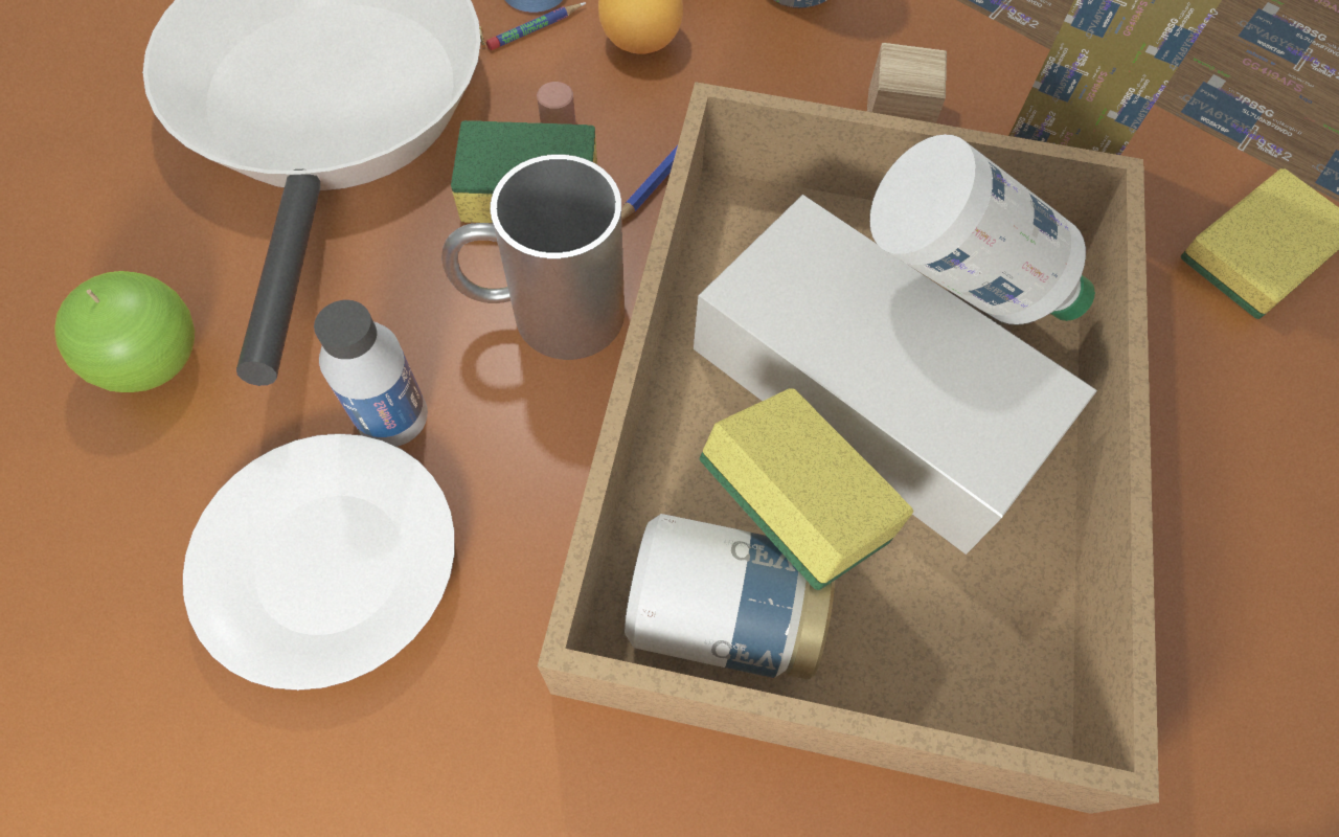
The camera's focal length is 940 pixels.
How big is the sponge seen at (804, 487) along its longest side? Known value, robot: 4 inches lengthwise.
4 inches
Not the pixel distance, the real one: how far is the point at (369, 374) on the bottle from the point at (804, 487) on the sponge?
9.7 inches
